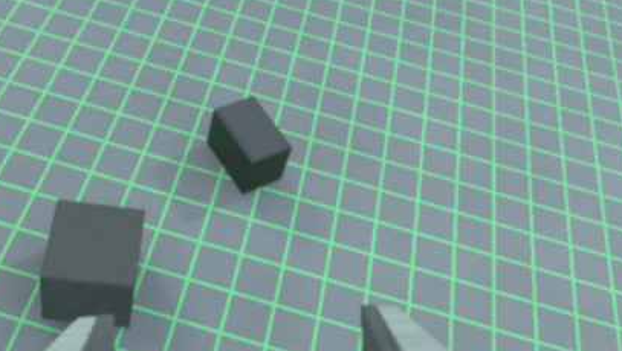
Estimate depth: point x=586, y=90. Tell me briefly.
Roughly 0.383m from the viewpoint.
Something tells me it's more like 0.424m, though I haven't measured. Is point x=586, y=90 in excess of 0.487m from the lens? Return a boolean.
false
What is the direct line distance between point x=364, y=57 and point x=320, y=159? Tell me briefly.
Looks like 0.07m.
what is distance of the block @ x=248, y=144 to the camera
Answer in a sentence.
The block @ x=248, y=144 sits about 0.282m away.
